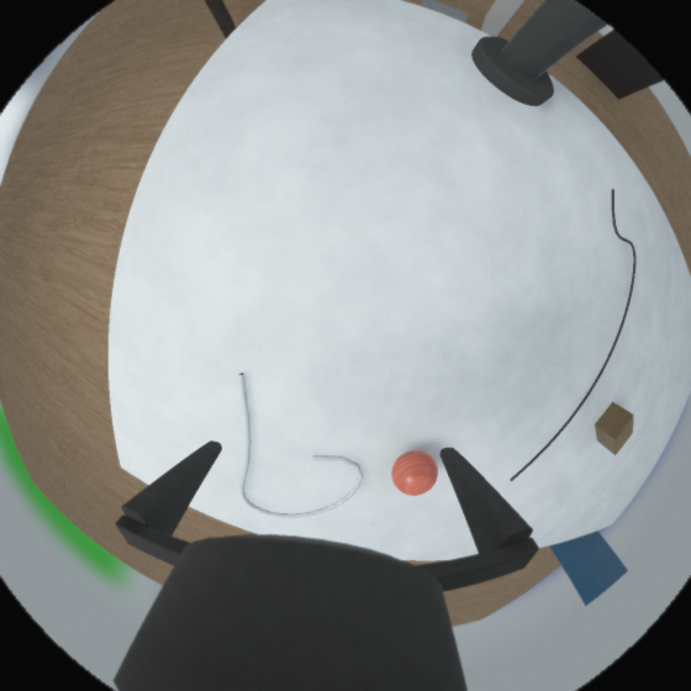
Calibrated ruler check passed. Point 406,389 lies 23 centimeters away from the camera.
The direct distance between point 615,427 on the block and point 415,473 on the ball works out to 34 centimeters.
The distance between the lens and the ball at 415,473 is 21 centimeters.
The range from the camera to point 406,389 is 23 centimeters.
